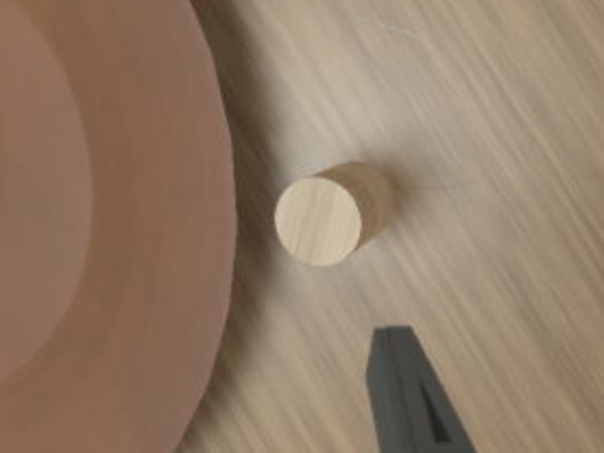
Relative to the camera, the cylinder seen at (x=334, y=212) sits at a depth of 22.7 cm.
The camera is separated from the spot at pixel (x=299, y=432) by 27.7 cm.
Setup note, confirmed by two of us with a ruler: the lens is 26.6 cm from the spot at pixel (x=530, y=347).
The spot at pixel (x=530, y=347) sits 26.6 cm from the camera.
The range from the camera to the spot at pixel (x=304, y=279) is 28.6 cm.
